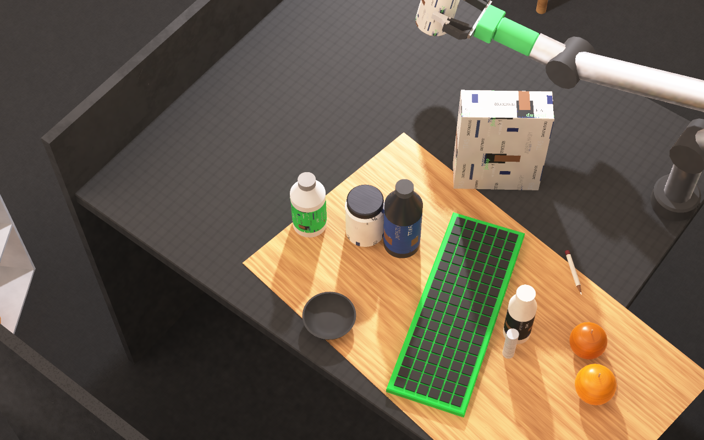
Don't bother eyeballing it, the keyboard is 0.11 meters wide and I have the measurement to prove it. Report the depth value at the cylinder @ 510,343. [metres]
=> 1.56
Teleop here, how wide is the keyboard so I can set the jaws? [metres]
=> 0.11
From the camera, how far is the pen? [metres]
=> 1.67
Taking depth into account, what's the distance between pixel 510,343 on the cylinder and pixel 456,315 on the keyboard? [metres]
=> 0.1
